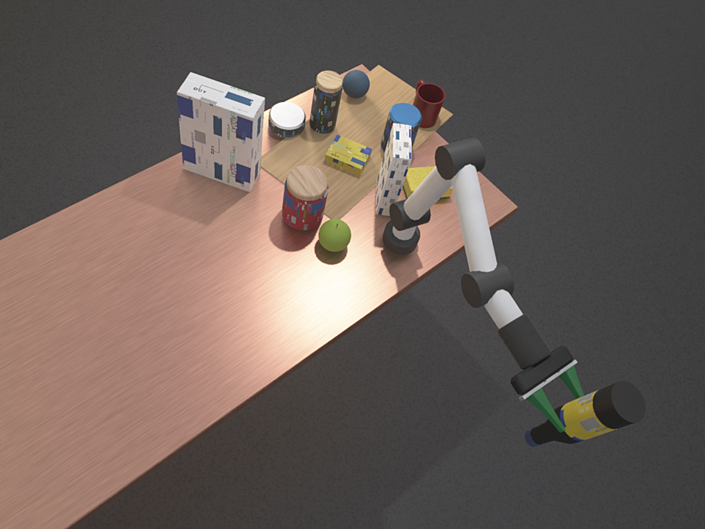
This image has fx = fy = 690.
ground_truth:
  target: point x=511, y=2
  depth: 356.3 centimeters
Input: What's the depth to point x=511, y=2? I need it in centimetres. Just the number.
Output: 356.3
